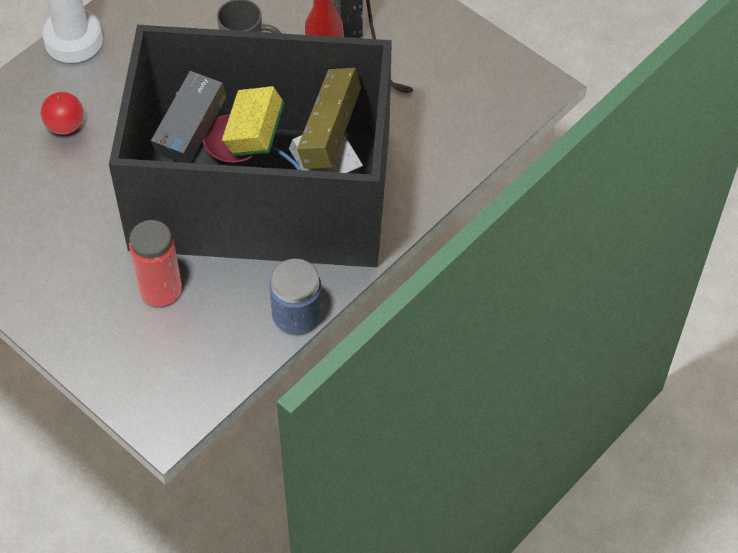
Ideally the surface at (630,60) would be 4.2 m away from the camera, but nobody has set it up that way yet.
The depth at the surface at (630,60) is 3.5 m.
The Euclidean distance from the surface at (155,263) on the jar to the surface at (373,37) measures 0.6 m.
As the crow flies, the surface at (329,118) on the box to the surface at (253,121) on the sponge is 0.1 m.
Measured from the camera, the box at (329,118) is 2.3 m away.
